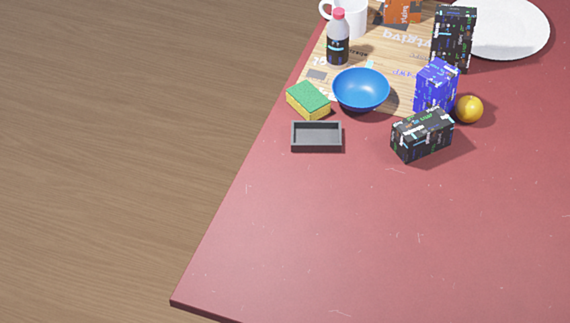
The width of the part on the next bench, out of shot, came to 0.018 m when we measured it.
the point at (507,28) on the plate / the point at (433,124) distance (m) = 0.5
